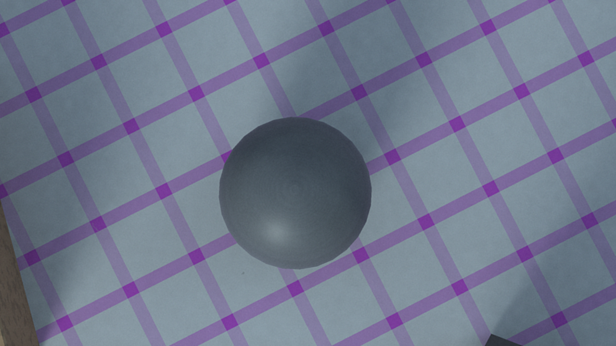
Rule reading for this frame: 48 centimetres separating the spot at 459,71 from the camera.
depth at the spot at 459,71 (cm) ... 48
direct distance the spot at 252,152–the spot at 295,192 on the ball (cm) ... 2
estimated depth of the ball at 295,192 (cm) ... 42
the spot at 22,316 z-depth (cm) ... 46
